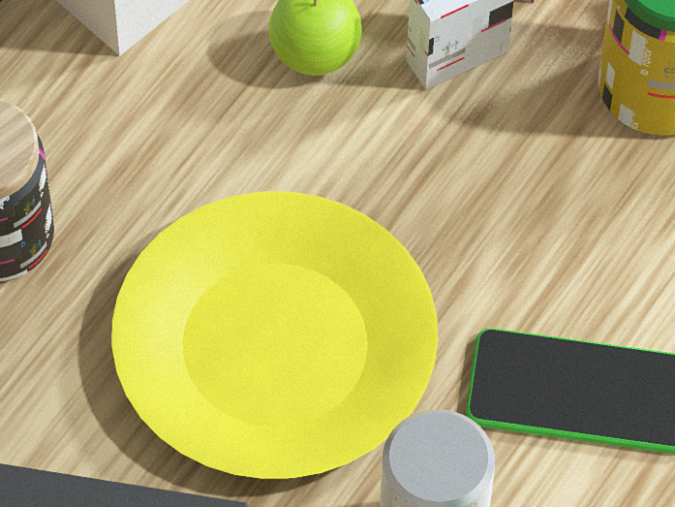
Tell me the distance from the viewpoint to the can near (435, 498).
1.8 m
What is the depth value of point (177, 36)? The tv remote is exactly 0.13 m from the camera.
2.1 m
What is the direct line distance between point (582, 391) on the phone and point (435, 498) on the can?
0.2 m
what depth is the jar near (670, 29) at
1.96 m
